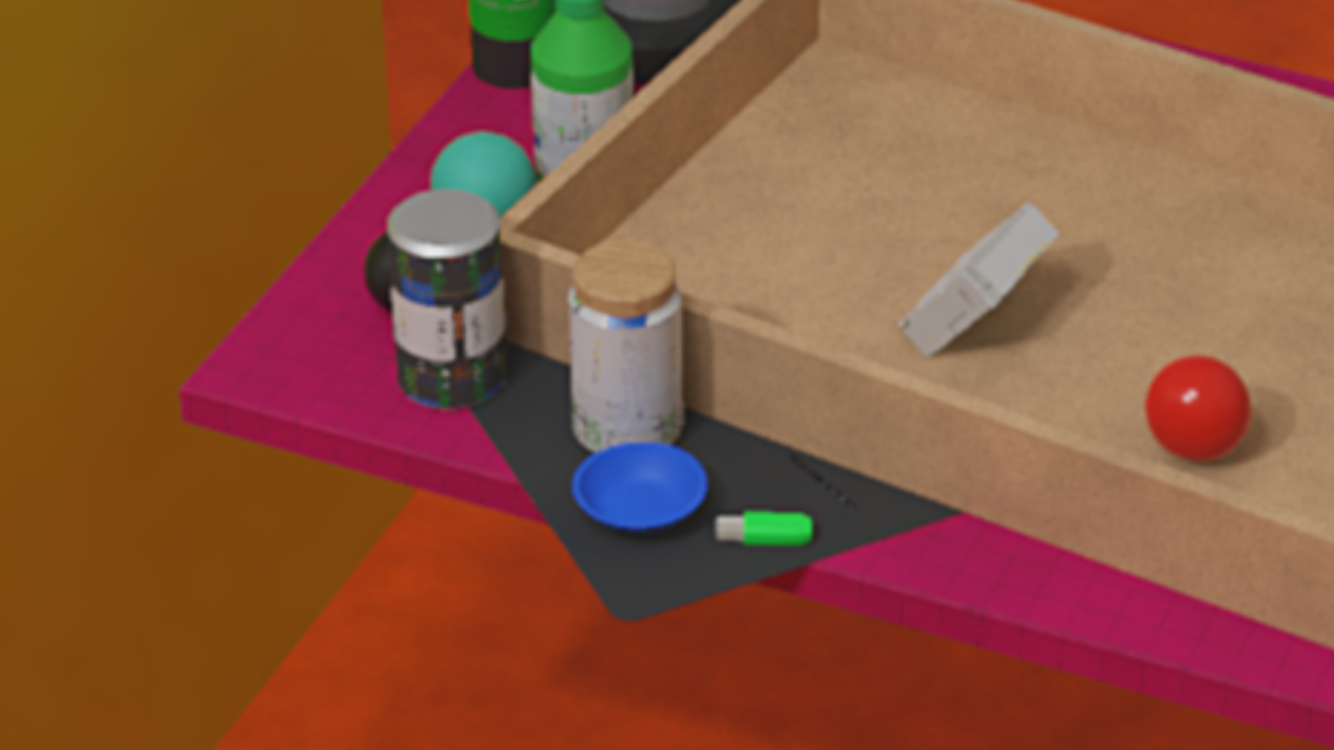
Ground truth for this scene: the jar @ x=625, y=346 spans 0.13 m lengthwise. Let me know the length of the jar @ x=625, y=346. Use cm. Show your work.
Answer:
Actual size = 13.0 cm (given)
No estimate is needed, so the answer is 13.0 cm.
